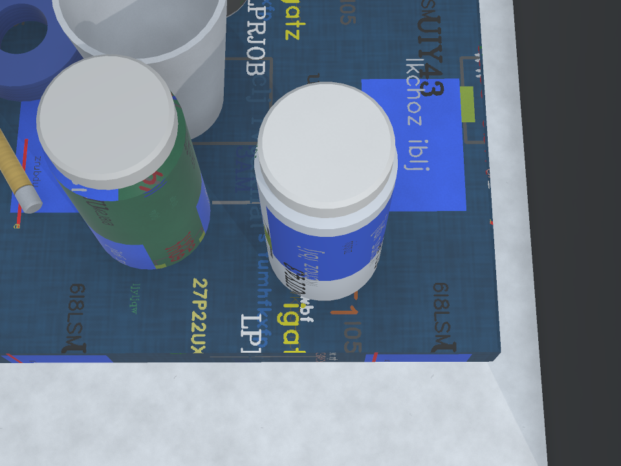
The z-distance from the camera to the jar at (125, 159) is 40.8cm.
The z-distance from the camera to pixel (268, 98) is 56cm.
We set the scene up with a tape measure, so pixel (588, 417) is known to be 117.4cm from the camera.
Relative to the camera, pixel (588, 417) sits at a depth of 117.4cm.
